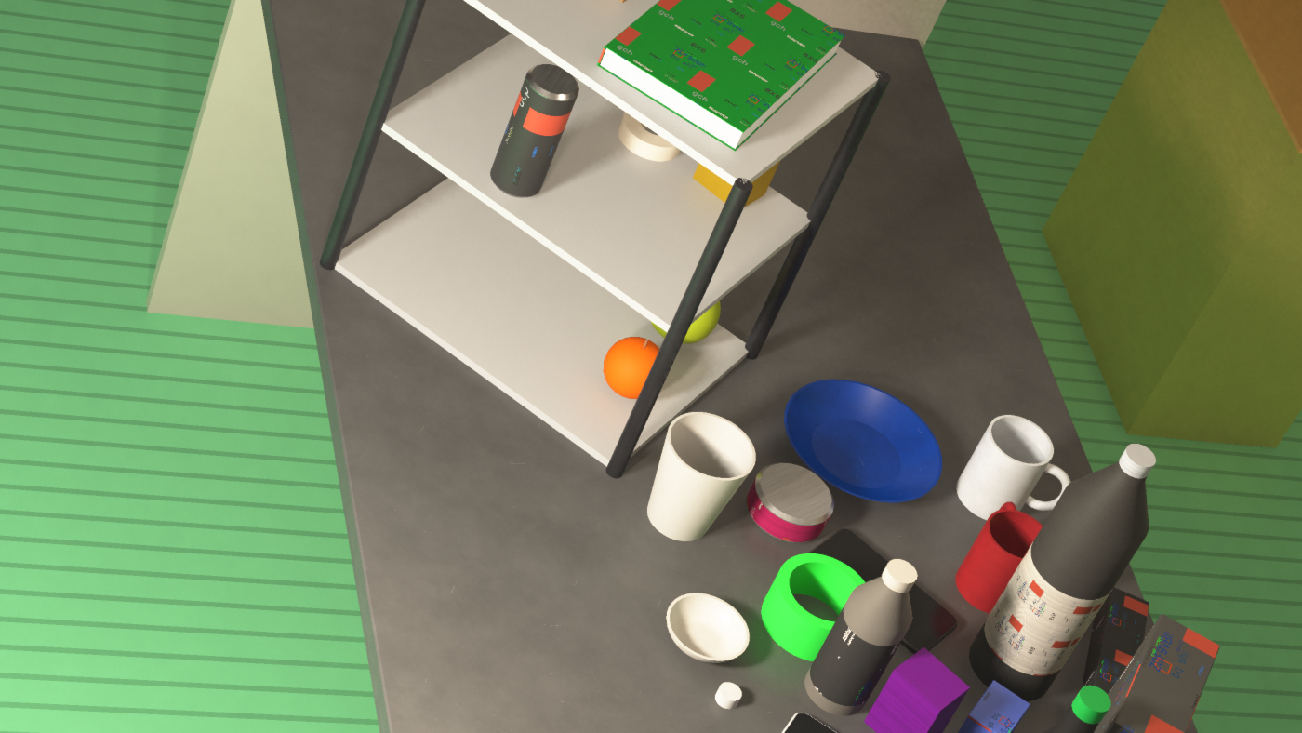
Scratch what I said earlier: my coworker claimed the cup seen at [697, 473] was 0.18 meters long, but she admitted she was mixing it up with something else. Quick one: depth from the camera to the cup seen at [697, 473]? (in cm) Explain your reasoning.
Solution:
Physical size: about 12.7 cm
Edges: (653, 525), (729, 421)
Size in the image = sqrt((729 - 653)^2 + (525 - 421)^2) = 129 px
Focal length: about 2900 px
Depth = focal length * physical size / size in the image = 2900 * 12.7 / 129 = 285.5 cm
